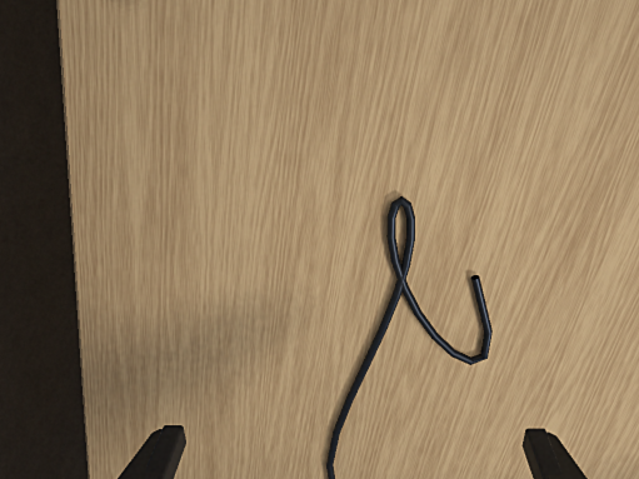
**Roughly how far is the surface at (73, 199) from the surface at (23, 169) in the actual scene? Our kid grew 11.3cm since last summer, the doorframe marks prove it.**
~67.4cm.

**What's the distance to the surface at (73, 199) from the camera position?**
~25.4cm.

